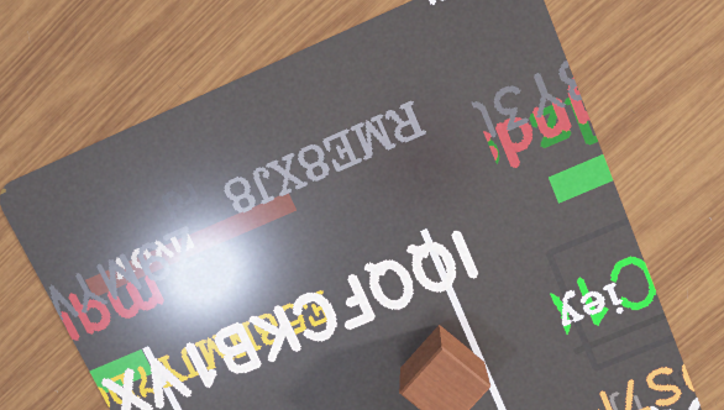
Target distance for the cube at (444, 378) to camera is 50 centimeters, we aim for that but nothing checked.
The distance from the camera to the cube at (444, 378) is 29.5 centimeters.
